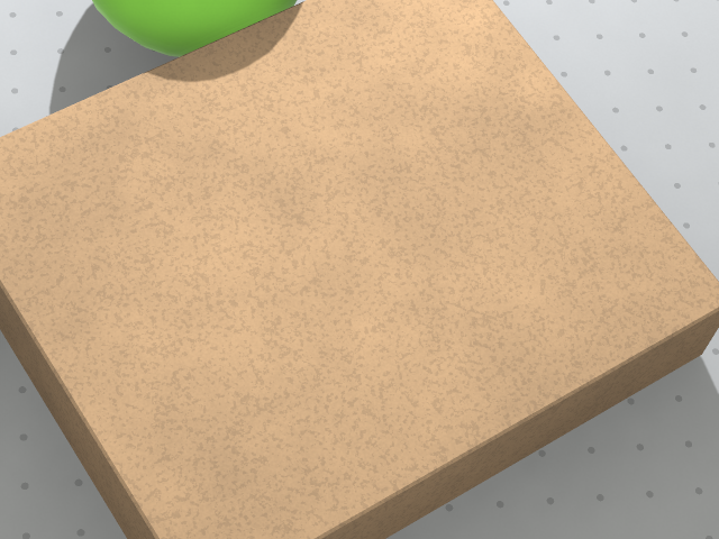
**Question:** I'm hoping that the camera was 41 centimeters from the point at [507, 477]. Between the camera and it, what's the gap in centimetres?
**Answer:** approximately 52.8 centimeters

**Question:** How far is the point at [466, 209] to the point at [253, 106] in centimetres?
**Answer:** approximately 7.2 centimeters

